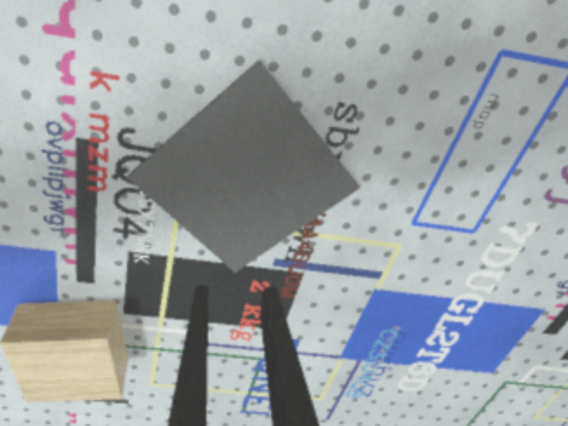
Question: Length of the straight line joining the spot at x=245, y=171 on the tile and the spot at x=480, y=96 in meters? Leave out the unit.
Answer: 0.114

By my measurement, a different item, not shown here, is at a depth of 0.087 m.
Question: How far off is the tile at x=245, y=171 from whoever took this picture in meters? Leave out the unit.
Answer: 0.225

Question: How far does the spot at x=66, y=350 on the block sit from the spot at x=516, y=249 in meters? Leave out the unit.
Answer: 0.267

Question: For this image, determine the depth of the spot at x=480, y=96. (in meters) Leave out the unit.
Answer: 0.227

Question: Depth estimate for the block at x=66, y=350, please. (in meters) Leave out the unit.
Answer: 0.235

